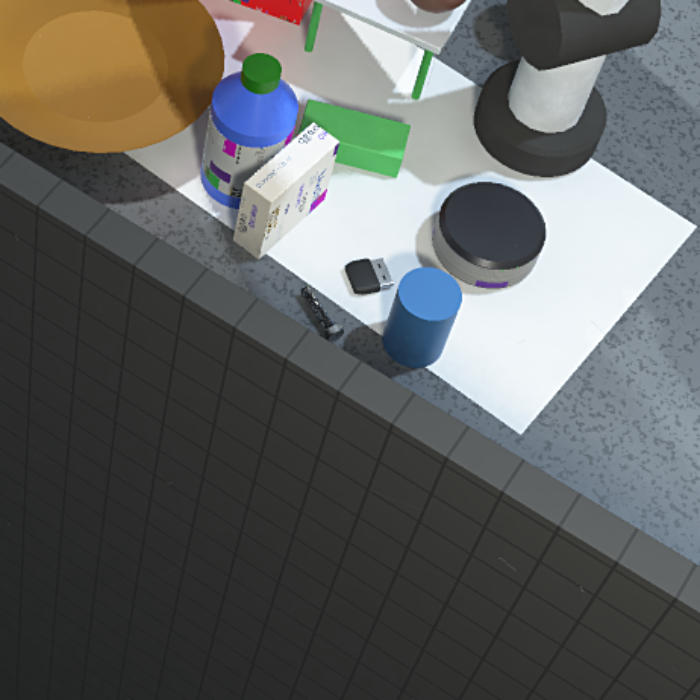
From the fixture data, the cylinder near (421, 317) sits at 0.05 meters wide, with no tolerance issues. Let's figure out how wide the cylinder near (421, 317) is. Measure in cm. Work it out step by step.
Physical size ~ 5.0 cm (as stated)
Answer: 5.0 cm
